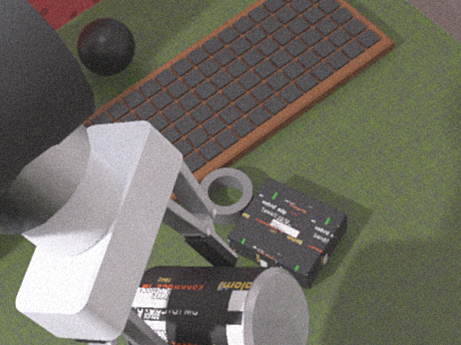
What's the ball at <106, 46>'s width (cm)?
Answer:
About 5.5 cm
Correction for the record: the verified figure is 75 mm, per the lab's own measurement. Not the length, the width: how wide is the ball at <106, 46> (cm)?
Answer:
7.5 cm
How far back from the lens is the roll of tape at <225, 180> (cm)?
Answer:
About 144.8 cm
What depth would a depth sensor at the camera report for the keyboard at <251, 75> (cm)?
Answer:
About 152 cm
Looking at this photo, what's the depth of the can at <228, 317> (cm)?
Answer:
About 103.5 cm
